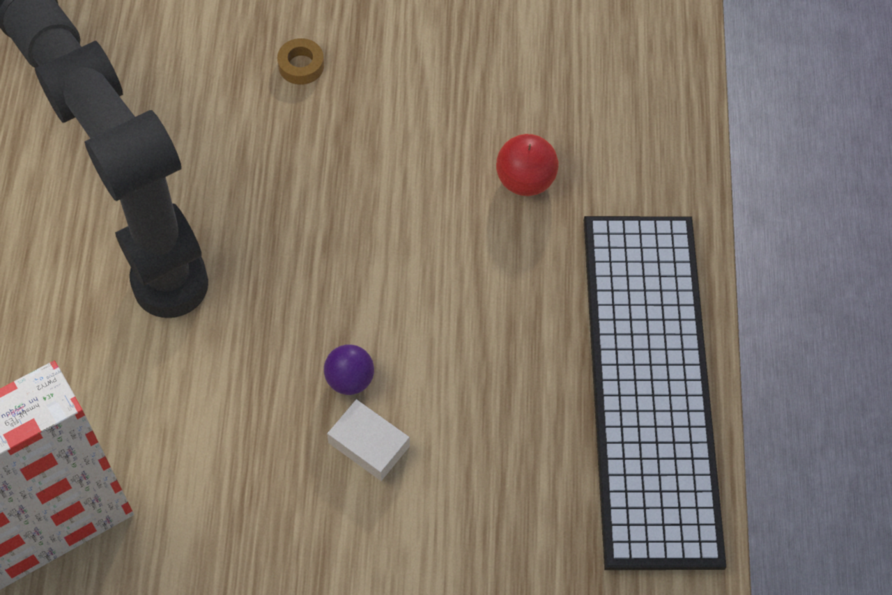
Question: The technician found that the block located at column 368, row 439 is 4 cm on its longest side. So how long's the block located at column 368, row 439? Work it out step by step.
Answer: Physical span = 4.0 cm (your figure)
No estimate is needed, so the answer is 4.0 cm.
